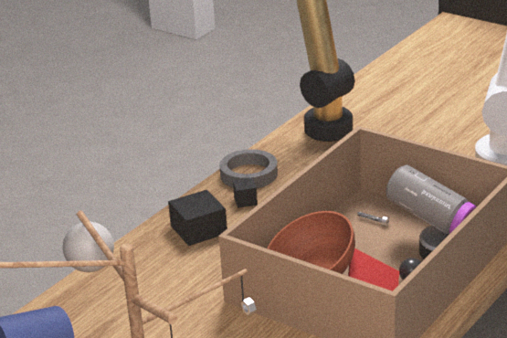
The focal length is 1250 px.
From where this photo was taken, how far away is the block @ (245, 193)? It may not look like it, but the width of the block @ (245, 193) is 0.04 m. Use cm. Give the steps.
True size = 4.0 cm, as given
Opposite edges: (234, 194), (256, 191)
Size in pixels = sqrt((256 - 234)^2 + (194 - 191)^2) = 22 px
Distance = focal length * true size / size in pixels = 1250 * 4.0 / 22 = 227.3 cm
